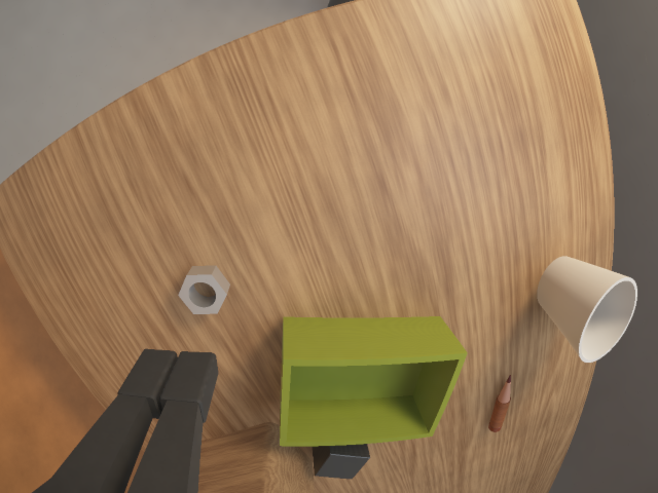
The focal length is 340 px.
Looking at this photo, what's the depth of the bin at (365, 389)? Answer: approx. 11.6 in
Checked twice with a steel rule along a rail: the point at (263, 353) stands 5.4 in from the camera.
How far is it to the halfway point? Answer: 2.7 in
